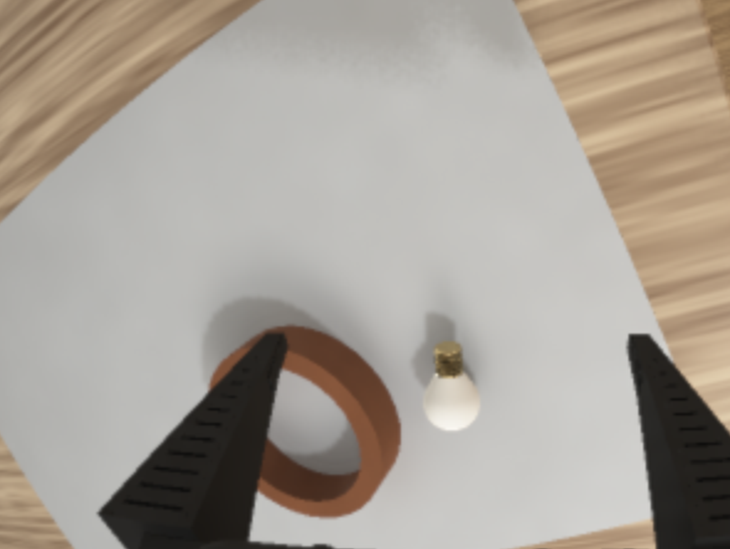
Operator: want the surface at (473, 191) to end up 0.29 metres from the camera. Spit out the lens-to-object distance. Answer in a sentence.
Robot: In camera coordinates, the surface at (473, 191) has a depth of 0.257 metres.
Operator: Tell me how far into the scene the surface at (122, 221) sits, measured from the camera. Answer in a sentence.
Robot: The depth of the surface at (122, 221) is 0.347 metres.
